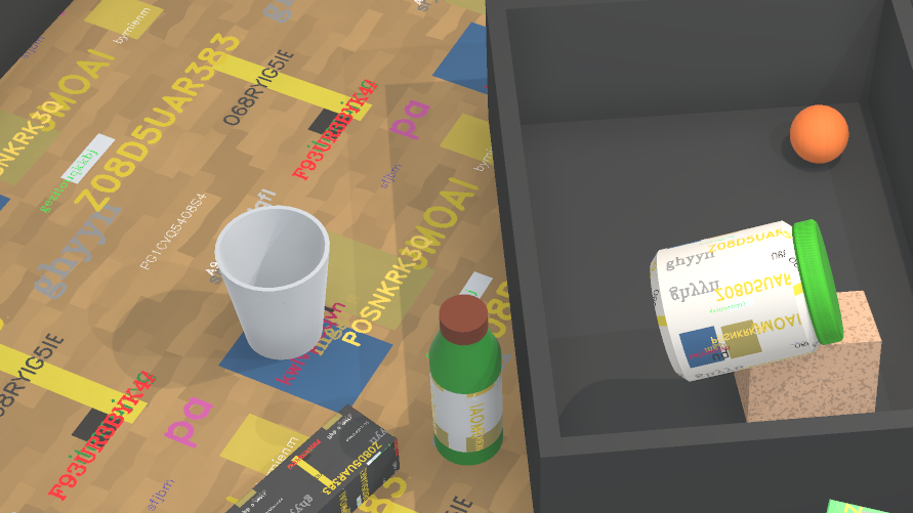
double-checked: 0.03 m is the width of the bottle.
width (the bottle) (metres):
0.03
